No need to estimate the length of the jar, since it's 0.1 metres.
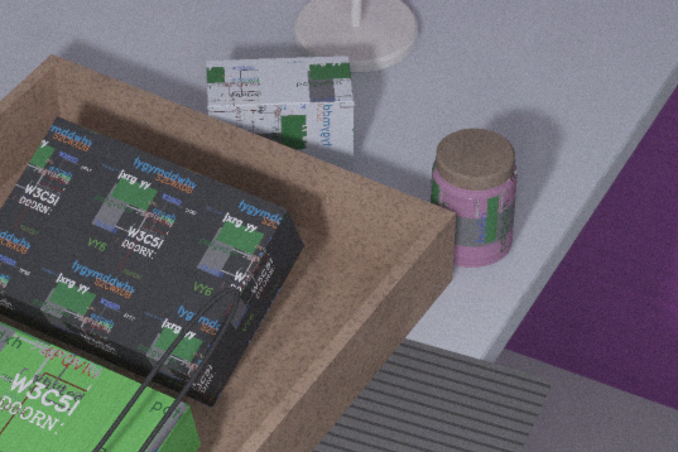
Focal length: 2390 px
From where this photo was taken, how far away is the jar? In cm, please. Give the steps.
Physical size = 10.0 cm (your figure)
Edge pixels: (468, 267), (477, 128)
Apparent size = sqrt((477 - 468)^2 + (267 - 128)^2) = 139 px
Distance = focal length * physical size / apparent size = 2390 * 10.0 / 139 = 171.9 cm
